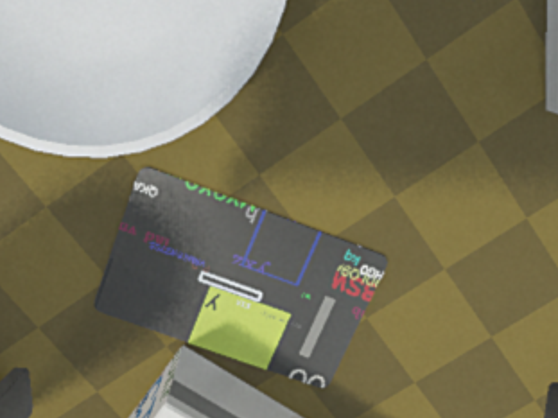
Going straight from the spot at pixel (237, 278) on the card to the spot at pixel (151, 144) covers 5.8 cm.
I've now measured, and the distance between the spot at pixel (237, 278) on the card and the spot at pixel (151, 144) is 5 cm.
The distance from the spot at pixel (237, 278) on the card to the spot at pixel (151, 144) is 5 cm.
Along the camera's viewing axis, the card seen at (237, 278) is 16.3 cm out.
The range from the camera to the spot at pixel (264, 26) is 12.4 cm.
